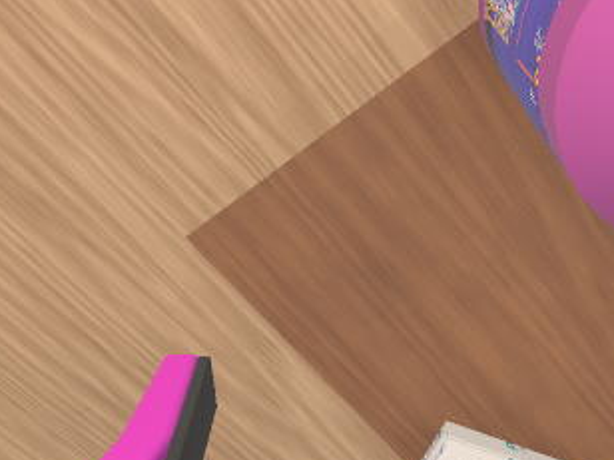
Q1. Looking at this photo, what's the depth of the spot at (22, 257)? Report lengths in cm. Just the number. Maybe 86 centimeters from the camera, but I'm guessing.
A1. 29.4

